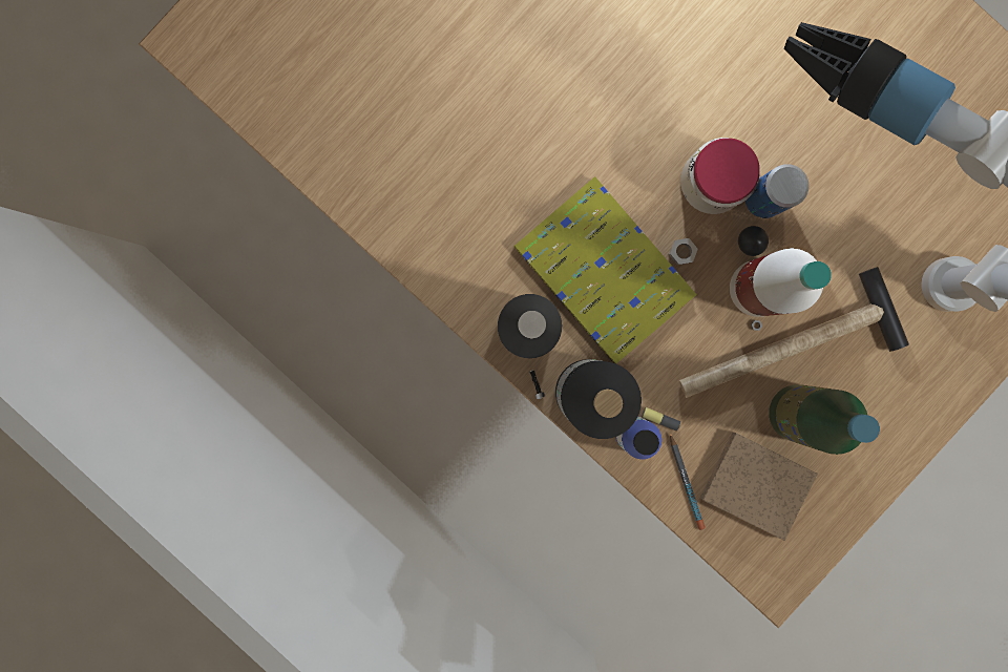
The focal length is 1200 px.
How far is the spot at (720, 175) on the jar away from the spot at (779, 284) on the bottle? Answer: approximately 0.19m
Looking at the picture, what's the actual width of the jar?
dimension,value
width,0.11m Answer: 0.11m
